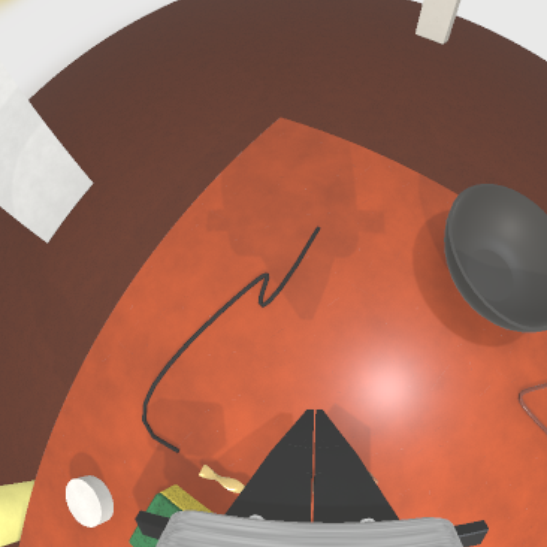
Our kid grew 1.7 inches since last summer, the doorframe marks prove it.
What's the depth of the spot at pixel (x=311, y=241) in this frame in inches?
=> The depth is 11.2 inches.
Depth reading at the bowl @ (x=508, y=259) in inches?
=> I'd say 9.9 inches.
